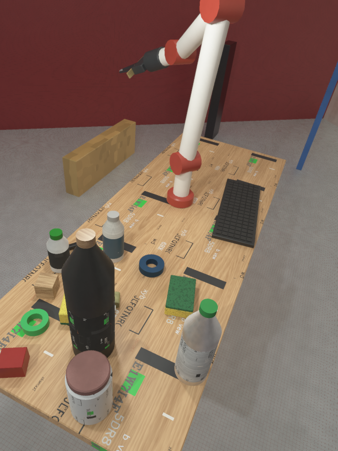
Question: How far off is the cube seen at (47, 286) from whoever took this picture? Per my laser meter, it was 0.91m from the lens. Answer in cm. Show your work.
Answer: Distance from the camera ≈ 91.0 cm (your figure)
There's nothing to calculate: the depth is 91.0 cm.
